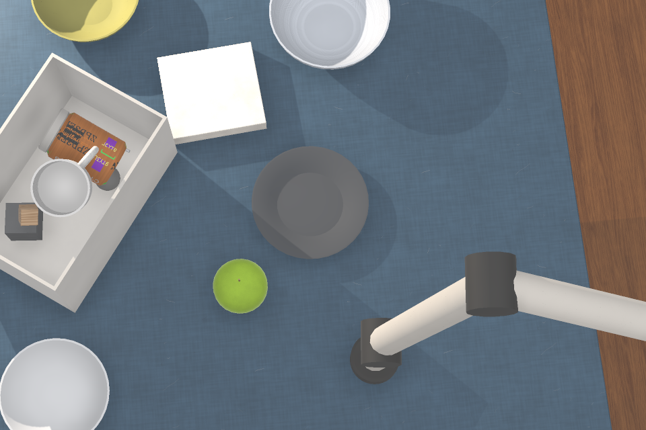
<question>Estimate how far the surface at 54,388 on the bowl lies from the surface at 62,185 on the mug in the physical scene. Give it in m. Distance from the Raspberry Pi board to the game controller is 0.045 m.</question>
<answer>0.31 metres</answer>
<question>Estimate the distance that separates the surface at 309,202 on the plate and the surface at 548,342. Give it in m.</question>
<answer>0.43 metres</answer>
